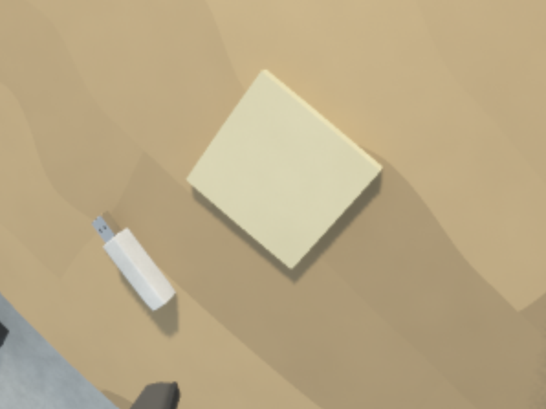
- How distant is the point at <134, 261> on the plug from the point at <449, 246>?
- 14 cm
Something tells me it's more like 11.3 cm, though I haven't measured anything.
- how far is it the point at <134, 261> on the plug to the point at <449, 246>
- 14 cm
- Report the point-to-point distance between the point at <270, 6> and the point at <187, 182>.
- 8.3 cm
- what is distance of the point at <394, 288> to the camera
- 22.1 cm
